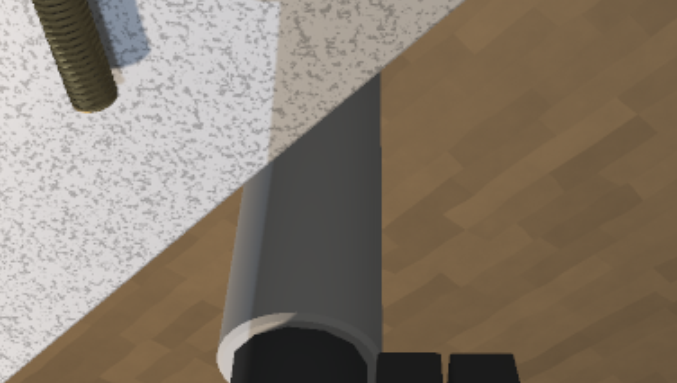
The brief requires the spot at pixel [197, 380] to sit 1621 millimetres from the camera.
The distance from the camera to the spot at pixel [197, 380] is 1895 millimetres.
